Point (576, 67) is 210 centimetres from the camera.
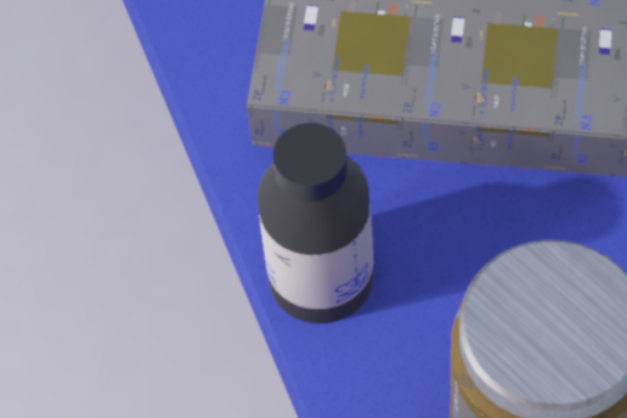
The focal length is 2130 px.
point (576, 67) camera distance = 210 centimetres
